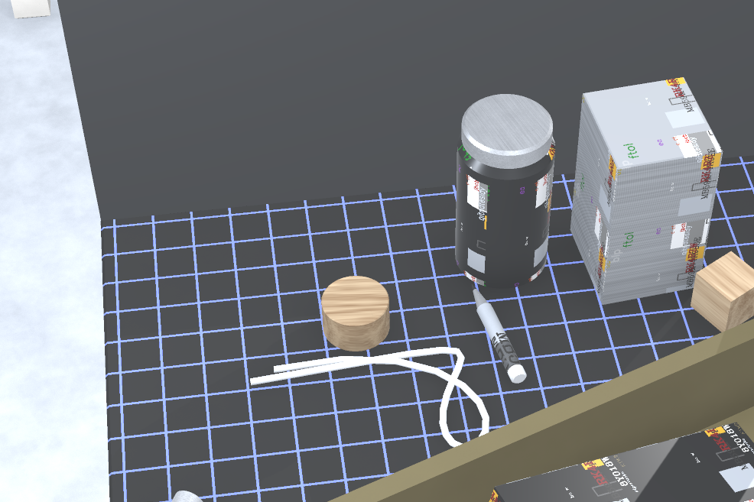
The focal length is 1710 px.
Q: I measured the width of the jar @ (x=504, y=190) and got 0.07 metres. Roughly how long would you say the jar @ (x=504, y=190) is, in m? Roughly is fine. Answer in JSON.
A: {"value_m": 0.15}
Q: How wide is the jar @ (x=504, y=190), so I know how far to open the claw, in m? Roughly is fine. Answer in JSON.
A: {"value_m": 0.07}
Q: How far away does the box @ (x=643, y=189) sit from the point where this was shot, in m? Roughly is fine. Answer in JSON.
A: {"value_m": 1.23}
